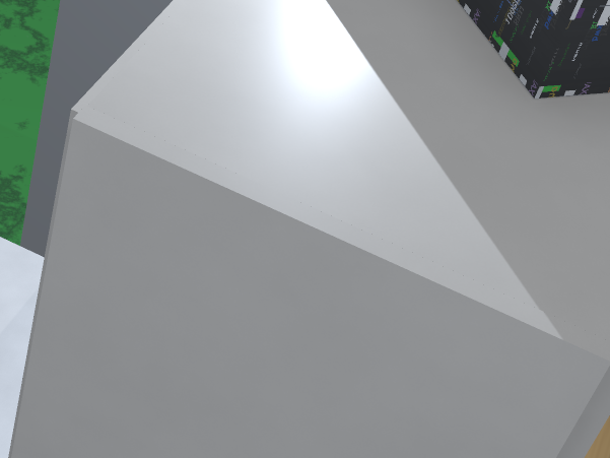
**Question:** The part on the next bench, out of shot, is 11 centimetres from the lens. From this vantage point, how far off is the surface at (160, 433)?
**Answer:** Roughly 64.6 centimetres

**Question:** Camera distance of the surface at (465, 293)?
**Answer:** Roughly 54.4 centimetres

